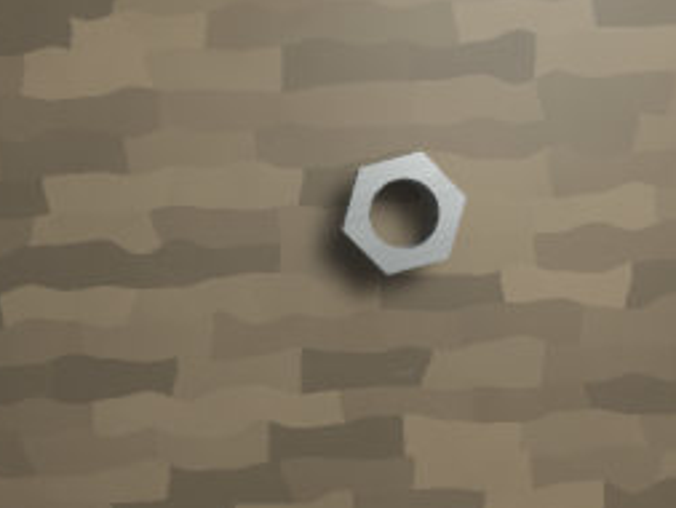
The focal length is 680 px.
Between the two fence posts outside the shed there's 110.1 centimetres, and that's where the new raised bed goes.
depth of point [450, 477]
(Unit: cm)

26.7

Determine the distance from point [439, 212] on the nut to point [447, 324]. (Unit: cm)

4.8

